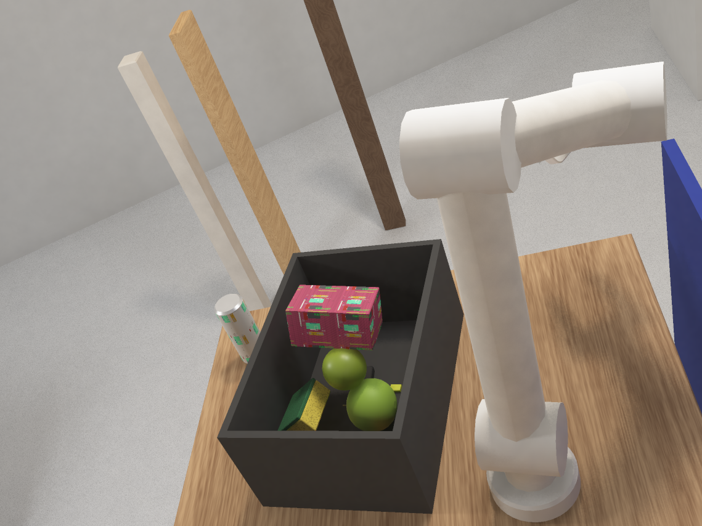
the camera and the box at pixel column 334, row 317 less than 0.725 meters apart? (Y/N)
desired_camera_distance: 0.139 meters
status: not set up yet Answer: N
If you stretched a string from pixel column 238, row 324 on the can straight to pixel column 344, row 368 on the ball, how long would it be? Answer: 0.276 meters
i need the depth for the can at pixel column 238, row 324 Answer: 1.312 meters
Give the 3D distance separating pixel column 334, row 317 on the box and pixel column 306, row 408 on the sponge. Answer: 0.148 meters
